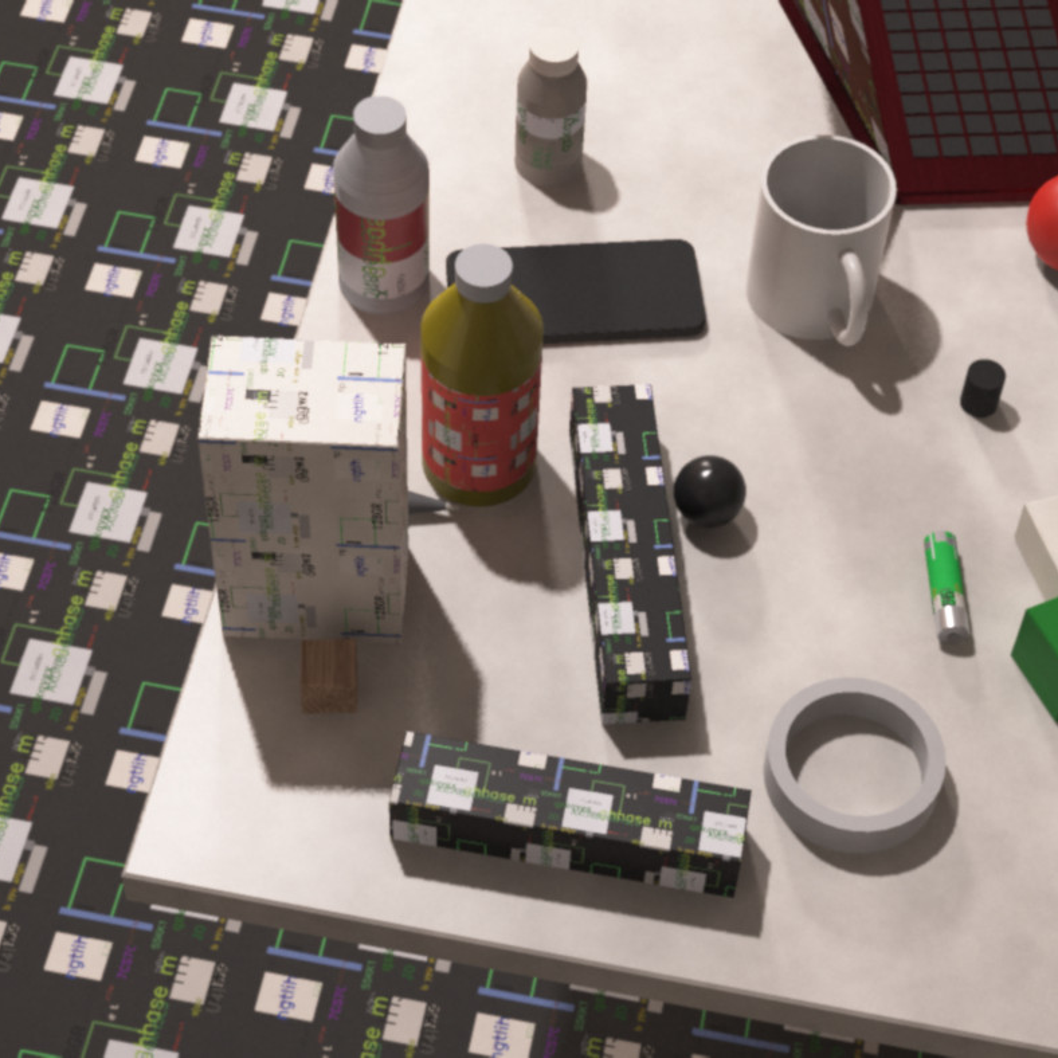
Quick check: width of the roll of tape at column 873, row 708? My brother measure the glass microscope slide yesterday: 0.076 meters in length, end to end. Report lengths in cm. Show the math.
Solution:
Distance from the camera ≈ 135.6 cm
Opposite edges: (769, 737), (937, 793)
Size in the image = √((937 - 769)² + (793 - 737)²) = 177 px
Focal length ≈ 2570 px
Actual size = distance from the camera × size in the image / focal length = 135.6 × 177 / 2570 = 9.3 cm
